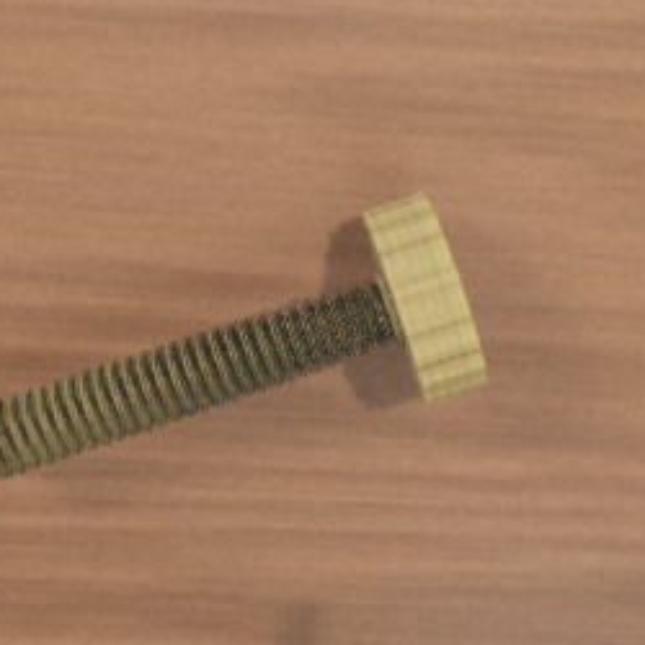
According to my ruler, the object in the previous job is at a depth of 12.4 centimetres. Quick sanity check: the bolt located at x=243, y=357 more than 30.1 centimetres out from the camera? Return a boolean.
False
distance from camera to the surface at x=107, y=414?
Roughly 25.7 centimetres.
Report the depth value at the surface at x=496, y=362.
Roughly 28.7 centimetres.
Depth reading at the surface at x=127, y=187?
Roughly 26.7 centimetres.
